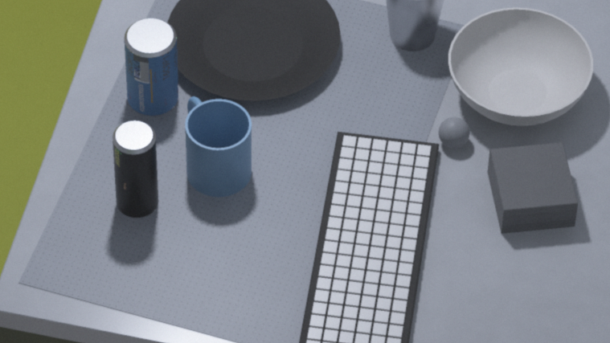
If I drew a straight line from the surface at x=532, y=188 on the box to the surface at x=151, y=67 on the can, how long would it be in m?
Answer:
0.5
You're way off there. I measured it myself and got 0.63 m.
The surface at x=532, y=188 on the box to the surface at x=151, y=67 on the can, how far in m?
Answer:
0.63
